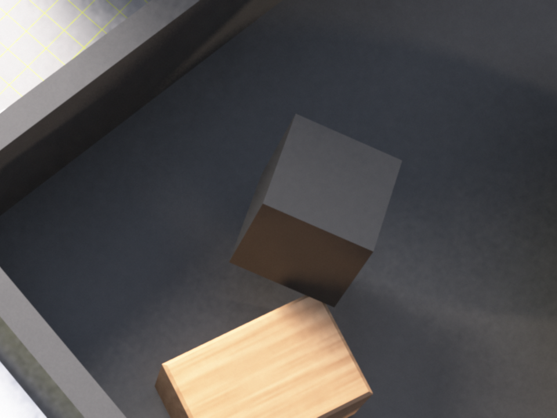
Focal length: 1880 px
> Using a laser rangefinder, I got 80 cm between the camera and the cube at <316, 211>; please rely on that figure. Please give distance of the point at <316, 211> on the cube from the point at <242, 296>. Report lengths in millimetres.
106 mm.
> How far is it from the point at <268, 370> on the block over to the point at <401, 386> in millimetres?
88 mm.
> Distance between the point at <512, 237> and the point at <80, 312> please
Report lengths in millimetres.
212 mm.
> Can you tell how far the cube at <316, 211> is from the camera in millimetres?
800 mm.
